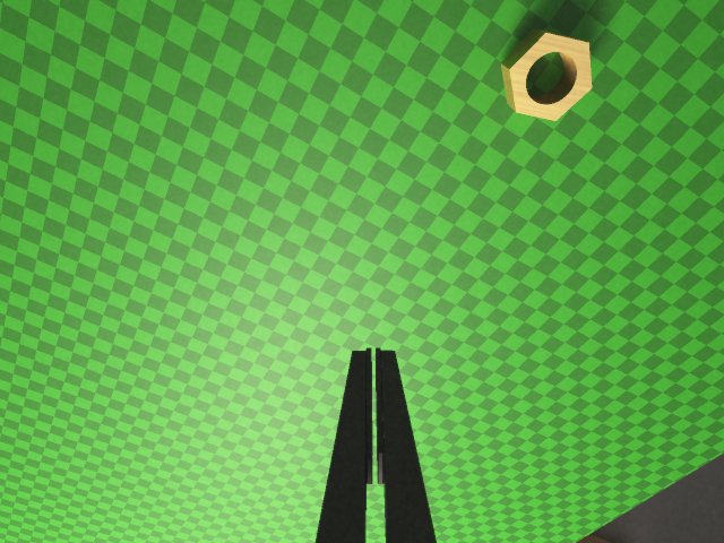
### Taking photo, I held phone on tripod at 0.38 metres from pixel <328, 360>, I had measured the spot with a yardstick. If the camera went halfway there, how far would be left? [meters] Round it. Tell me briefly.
That would be 0.19 metres.

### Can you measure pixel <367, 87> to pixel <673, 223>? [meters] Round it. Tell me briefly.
Straight line: 0.22 metres.

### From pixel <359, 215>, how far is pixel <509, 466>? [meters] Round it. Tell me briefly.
0.31 metres

